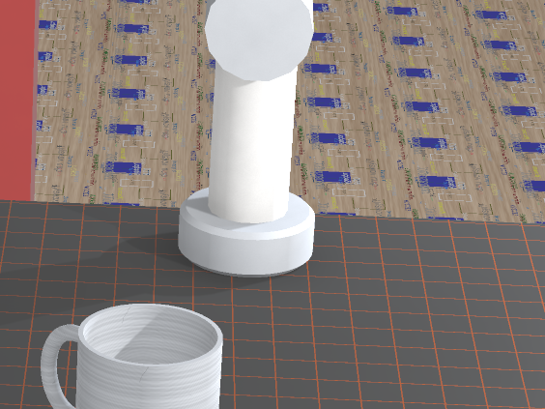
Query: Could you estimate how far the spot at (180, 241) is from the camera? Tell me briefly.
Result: 197 cm or so.
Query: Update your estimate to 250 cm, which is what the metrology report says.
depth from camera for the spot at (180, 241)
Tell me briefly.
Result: 250 cm.
